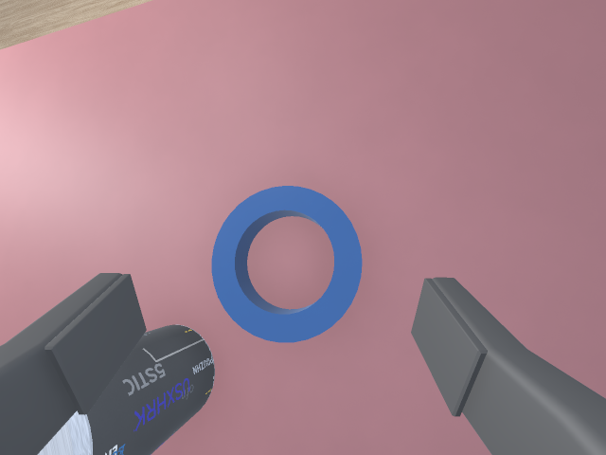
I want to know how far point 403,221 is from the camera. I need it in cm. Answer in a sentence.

Relative to the camera, point 403,221 sits at a depth of 20.4 cm.

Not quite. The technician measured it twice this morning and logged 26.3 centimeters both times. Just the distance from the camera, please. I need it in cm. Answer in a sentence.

Point 403,221 has a depth from the camera of 26.3 cm.

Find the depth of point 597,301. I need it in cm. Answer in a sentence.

Point 597,301 sits 22.2 cm from the camera.

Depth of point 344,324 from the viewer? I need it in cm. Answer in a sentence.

The distance from the camera to point 344,324 is 25.9 cm.

